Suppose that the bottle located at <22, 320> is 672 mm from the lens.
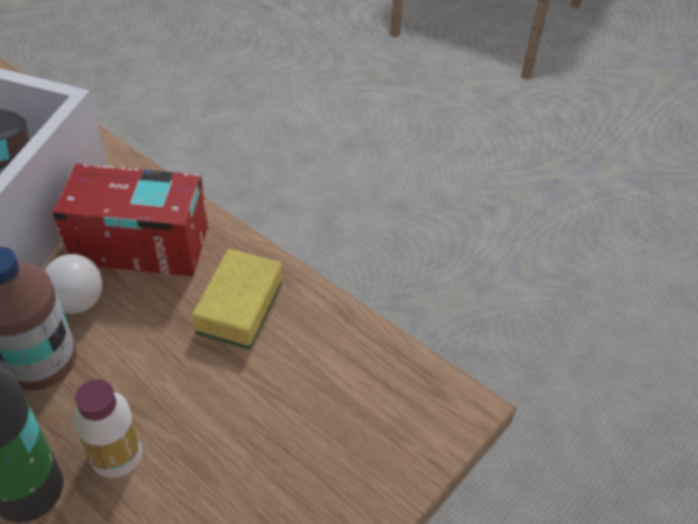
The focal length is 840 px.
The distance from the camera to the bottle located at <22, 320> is 672 mm.
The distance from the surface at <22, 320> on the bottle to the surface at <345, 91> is 1592 mm.
